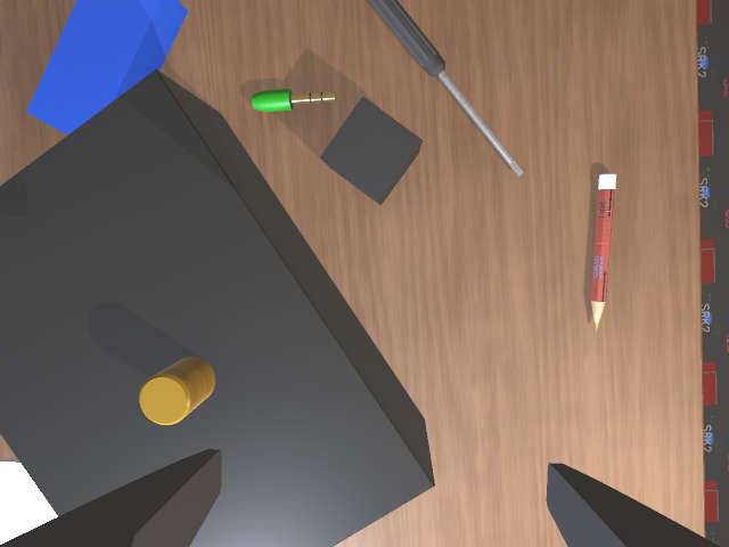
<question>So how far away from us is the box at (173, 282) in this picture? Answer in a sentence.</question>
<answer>The z-distance from the camera to the box at (173, 282) is 241 mm.</answer>
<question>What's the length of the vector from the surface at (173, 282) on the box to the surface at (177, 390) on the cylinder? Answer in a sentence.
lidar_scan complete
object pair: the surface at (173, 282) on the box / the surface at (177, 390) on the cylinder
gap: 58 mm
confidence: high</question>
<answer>From the surface at (173, 282) on the box to the surface at (177, 390) on the cylinder it is 58 mm.</answer>
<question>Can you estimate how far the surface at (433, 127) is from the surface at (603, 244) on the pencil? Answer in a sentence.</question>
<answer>From the surface at (603, 244) on the pencil to the surface at (433, 127) it is 133 mm.</answer>
